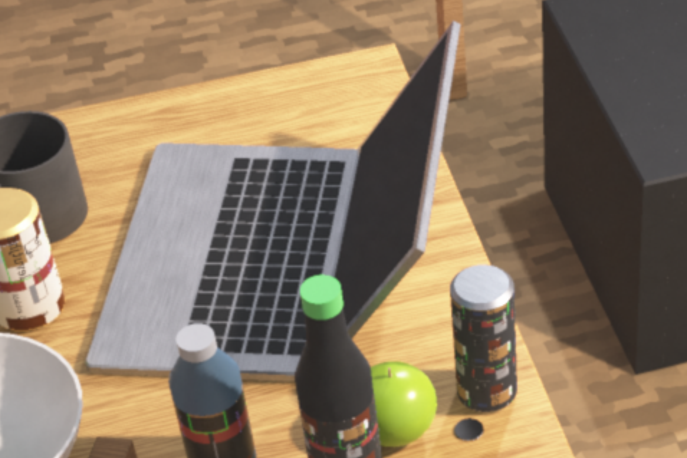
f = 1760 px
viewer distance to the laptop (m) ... 1.7
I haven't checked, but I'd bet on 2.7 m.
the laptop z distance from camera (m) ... 1.7
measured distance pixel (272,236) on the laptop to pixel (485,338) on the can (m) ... 0.3
